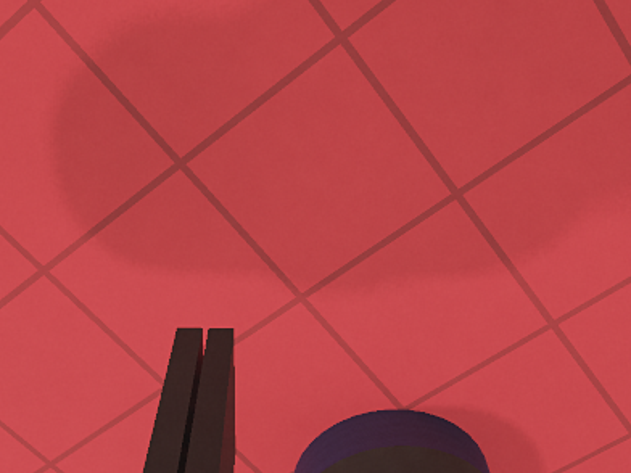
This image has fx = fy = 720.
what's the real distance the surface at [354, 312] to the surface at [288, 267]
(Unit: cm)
2.2 centimeters
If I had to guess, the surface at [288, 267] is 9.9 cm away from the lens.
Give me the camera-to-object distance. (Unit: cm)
18.6 centimeters
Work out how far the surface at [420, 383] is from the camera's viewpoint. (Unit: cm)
20.4 centimeters
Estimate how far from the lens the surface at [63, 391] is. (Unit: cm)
20.1 centimeters
